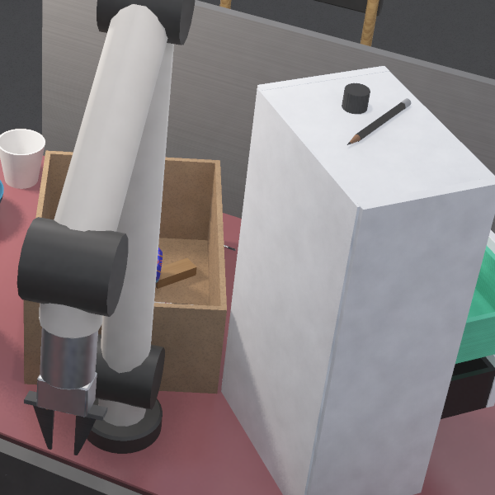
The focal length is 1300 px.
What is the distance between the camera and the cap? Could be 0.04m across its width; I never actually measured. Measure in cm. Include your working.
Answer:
Real span ≈ 3.2 cm
Edges: (343, 96), (368, 100)
Span in pixels = √((368 − 343)² + (100 − 96)²) = 25 px
Distance from the camera = focal length × real span ÷ span in pixels = 1300 × 3.2 ÷ 25 = 166.4 cm
